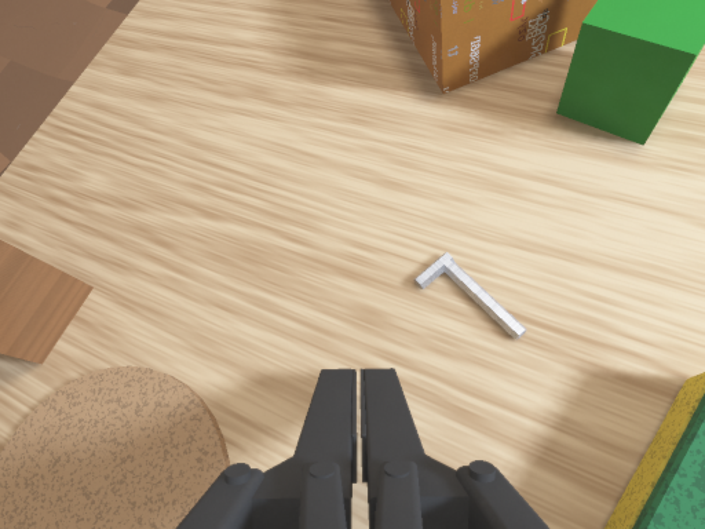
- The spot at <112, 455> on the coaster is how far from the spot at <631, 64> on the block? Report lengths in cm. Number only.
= 21.8
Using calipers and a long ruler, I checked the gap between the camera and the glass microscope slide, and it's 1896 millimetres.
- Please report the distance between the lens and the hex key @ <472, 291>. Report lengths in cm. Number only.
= 15.9
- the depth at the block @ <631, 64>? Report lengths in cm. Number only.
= 15
